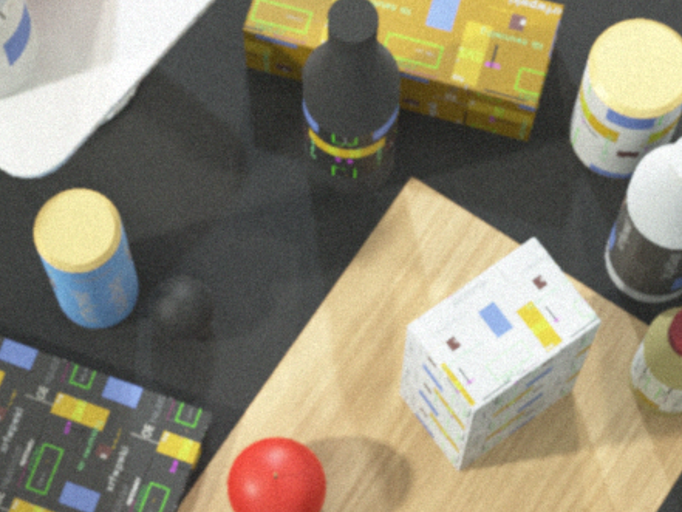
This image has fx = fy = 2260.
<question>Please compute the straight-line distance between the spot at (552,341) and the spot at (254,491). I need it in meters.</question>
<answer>about 0.22 metres</answer>
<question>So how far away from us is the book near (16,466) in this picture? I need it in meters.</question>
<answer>about 1.43 metres</answer>
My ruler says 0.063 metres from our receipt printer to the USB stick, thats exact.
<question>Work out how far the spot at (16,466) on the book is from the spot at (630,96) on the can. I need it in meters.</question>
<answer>about 0.45 metres</answer>
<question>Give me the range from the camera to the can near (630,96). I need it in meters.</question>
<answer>about 1.4 metres</answer>
